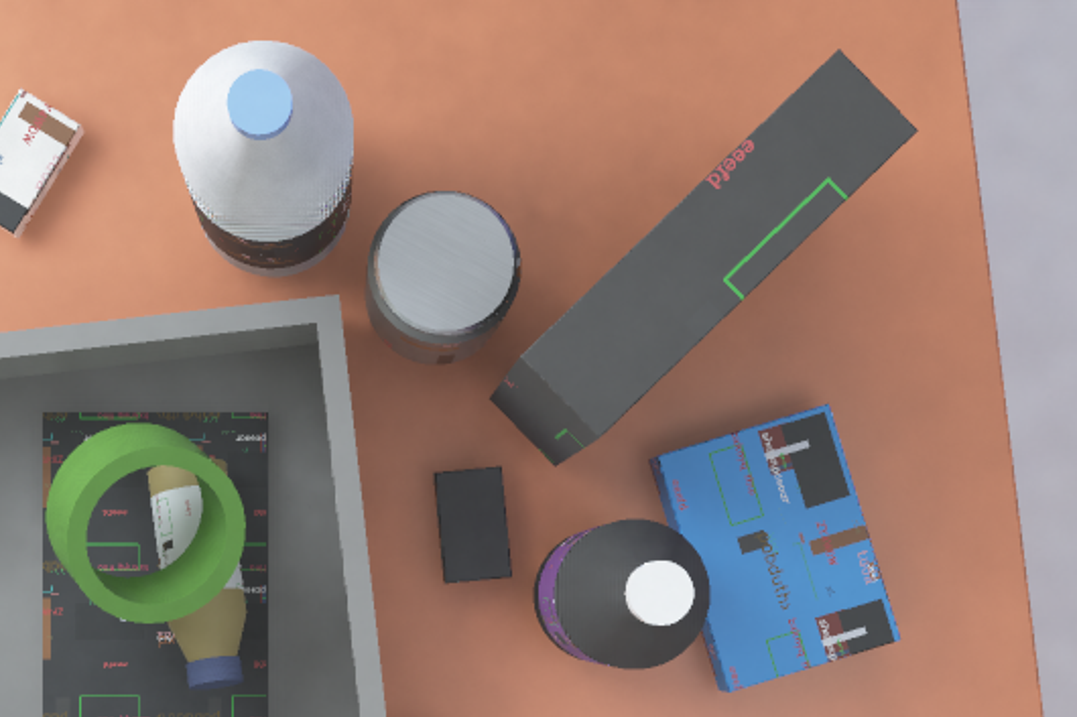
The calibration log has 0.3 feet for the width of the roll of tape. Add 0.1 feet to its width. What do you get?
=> 0.4 feet
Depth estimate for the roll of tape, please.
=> About 4.3 feet
